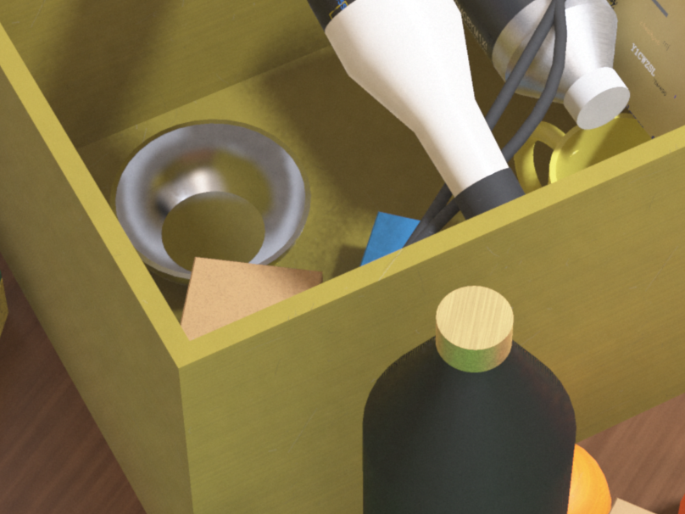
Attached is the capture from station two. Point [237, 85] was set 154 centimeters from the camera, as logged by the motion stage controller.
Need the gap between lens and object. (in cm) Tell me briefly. It's 154 centimeters away.
